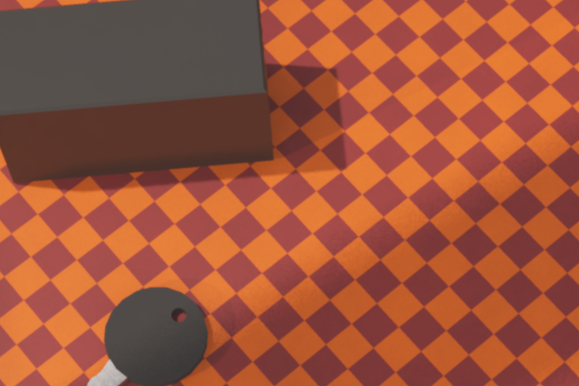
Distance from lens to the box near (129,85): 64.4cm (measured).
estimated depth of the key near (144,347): 66.1cm
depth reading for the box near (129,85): 64.4cm
